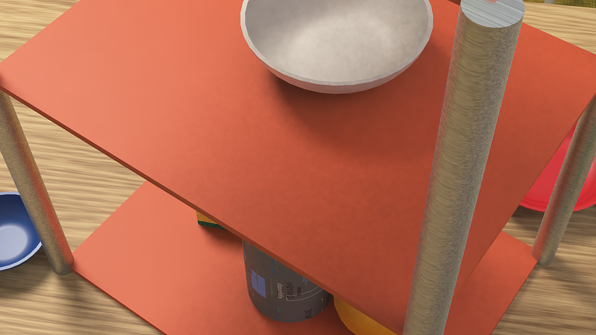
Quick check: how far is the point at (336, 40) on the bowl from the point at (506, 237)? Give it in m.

0.284m.

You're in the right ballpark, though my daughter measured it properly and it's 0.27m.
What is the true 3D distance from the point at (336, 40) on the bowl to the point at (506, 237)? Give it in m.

0.27m.

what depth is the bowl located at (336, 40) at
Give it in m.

0.569m.

